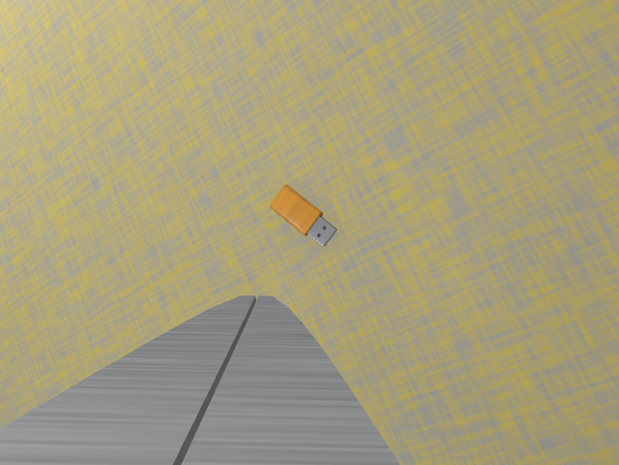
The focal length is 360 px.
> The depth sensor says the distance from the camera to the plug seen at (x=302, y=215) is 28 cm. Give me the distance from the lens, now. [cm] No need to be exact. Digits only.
28
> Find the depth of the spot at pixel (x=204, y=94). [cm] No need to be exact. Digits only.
32
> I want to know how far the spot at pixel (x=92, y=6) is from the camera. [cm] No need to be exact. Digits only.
36
